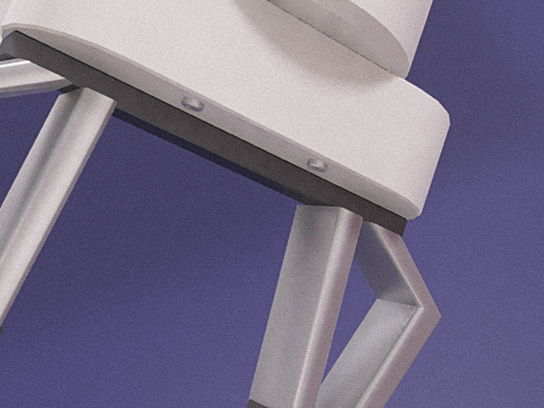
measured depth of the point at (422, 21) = 20.4 centimeters
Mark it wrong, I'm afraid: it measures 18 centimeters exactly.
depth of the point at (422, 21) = 18 centimeters
